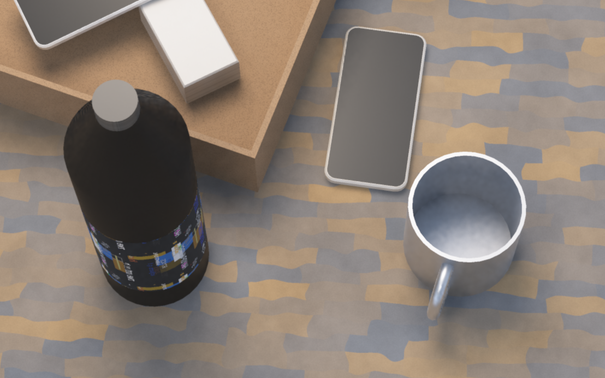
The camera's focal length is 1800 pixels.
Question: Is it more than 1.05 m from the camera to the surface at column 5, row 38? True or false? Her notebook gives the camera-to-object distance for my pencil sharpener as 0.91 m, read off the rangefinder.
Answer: True

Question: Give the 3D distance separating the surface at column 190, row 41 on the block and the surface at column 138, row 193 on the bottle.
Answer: 0.29 m

